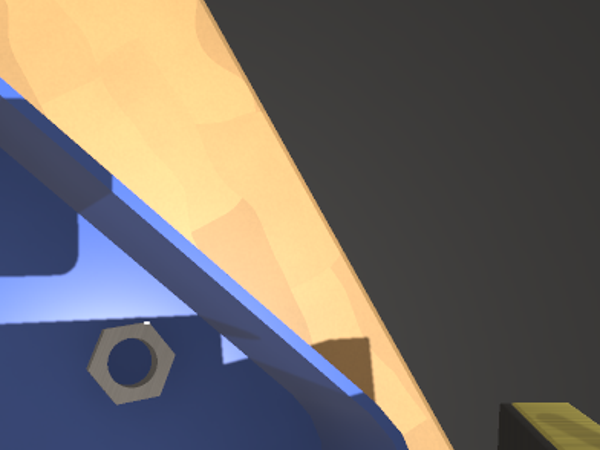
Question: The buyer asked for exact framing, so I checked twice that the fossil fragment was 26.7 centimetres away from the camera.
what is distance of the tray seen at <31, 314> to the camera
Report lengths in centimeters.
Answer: 14.4 centimetres.

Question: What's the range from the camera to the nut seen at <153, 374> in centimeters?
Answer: 14.4 centimetres.

